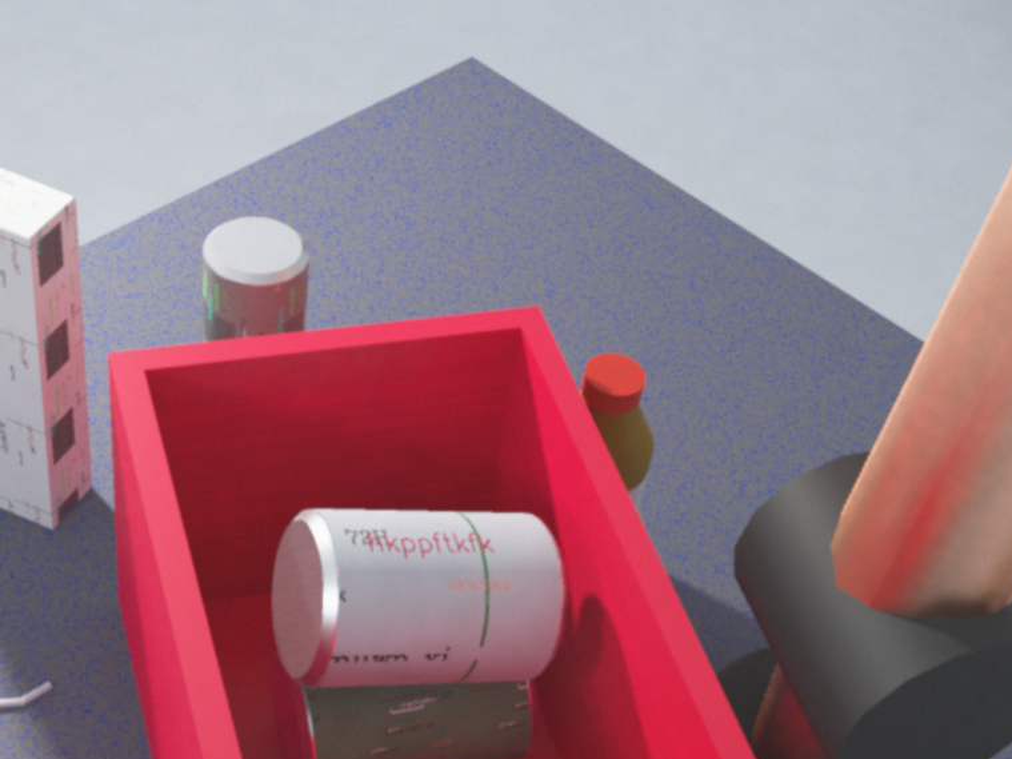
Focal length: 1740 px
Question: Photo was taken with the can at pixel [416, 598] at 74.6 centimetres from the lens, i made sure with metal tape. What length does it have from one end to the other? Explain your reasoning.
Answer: Distance ≈ 74.6 cm (as stated)
Edges: (272, 598), (566, 598)
Apparent size = 566 − 272 = 294 px
Real size = distance × apparent size / focal length = 74.6 × 294 / 1740 = 12.6 cm
